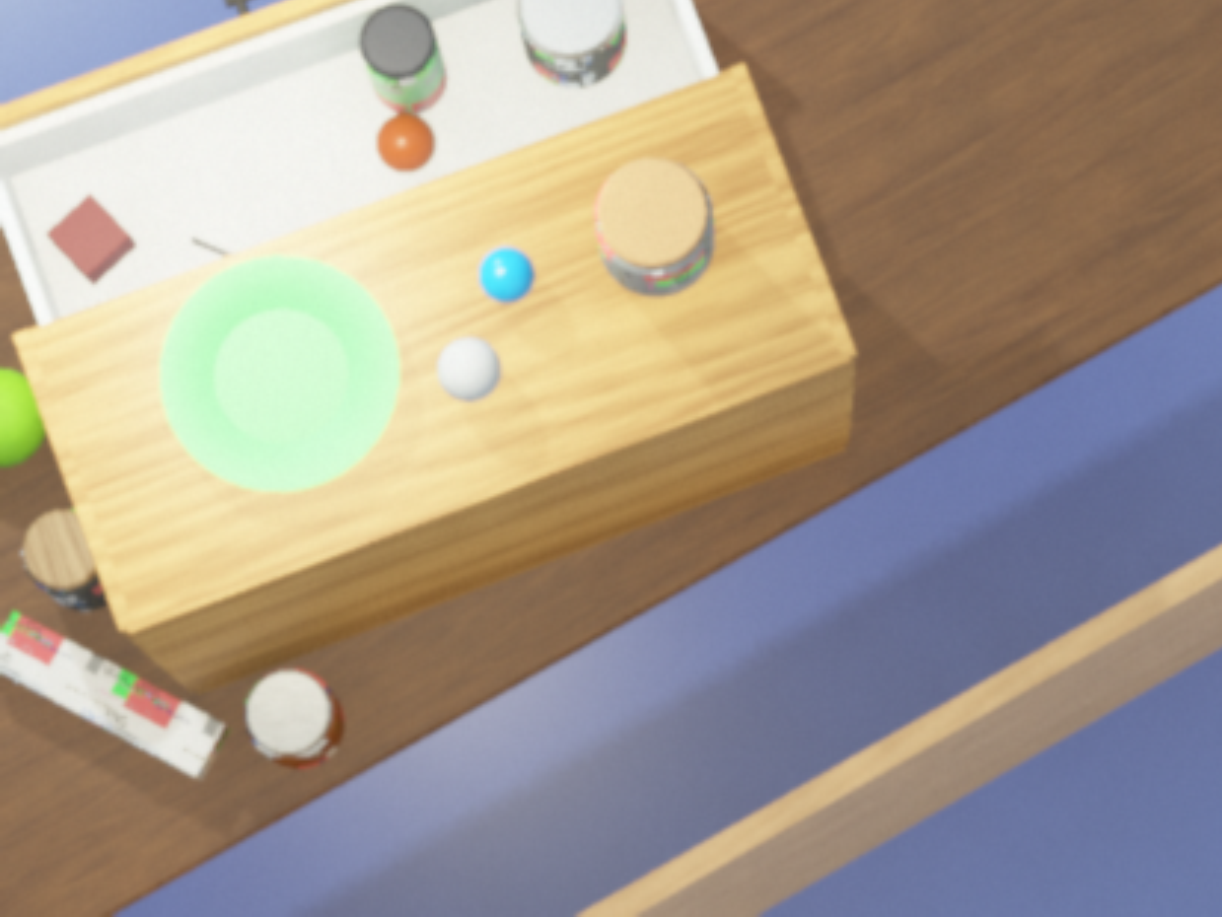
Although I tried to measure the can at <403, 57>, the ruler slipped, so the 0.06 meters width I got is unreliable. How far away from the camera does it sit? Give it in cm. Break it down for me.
Real size ≈ 5.2 cm
Opposite edges: (367, 71), (440, 47)
Apparent size = √((440 - 367)² + (71 - 47)²) = 77 px
Focal length ≈ 5600 px
Depth = focal length · real size / apparent size = 5600 · 5.2 / 77 = 378.2 cm
